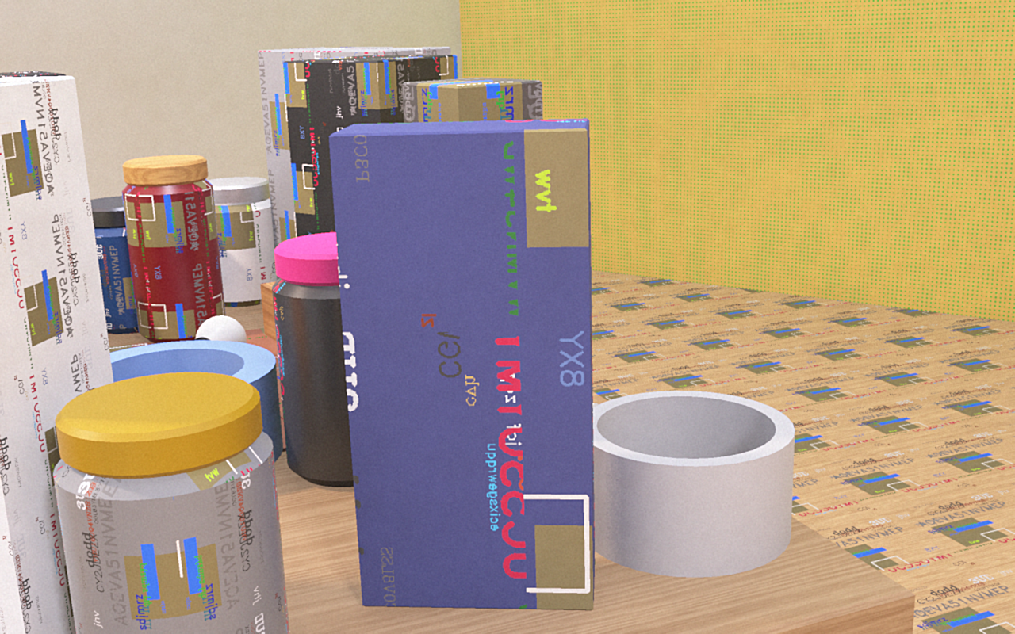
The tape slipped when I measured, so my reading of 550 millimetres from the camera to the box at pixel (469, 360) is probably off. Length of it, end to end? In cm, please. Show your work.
Distance from the camera ≈ 41.8 cm
Edges: (459, 121), (465, 608)
Span in the image = √((465 - 459)² + (608 - 121)²) = 487 px
Focal length ≈ 1130 px
Real span = distance from the camera · span in the image / focal length = 41.8 · 487 / 1130 = 18.0 cm
